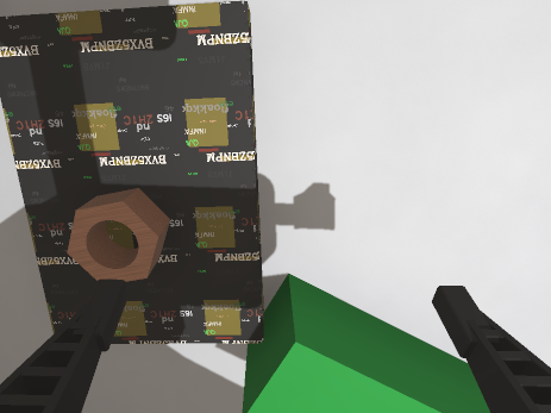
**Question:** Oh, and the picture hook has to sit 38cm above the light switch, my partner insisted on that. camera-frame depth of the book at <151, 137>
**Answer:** 16.4cm.

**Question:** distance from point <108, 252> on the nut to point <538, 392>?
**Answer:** 16.5cm.

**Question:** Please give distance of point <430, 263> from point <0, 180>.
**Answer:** 25.6cm.

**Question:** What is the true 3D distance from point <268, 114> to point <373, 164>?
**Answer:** 6.3cm.

